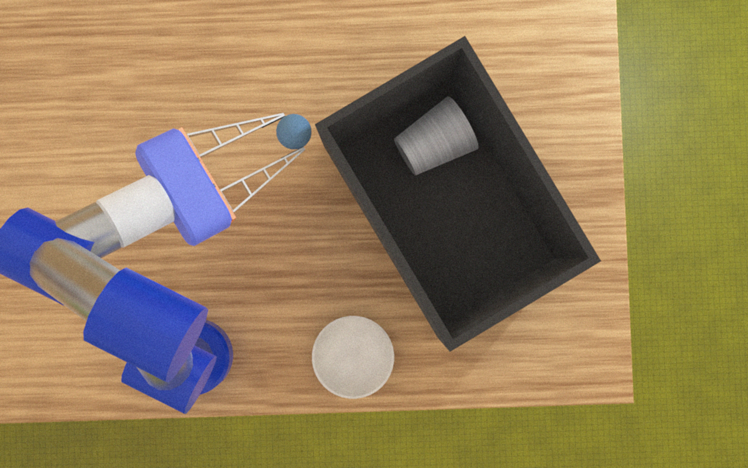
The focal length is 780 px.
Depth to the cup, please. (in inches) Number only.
38.7
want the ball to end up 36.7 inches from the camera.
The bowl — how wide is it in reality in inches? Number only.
4.2
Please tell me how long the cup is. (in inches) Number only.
3.7
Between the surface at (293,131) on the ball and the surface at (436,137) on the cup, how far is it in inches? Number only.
7.2
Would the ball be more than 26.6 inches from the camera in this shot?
yes
